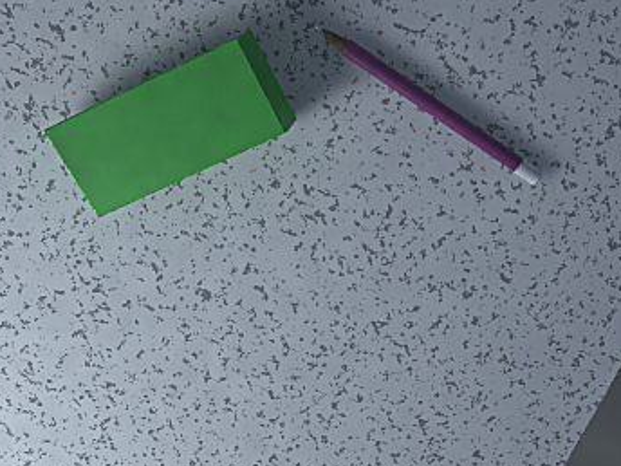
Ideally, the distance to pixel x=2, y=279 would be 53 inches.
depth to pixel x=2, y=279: 17 inches.
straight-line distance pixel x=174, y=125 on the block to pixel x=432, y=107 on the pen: 5 inches.
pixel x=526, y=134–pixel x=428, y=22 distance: 3 inches.
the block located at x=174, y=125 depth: 14 inches.
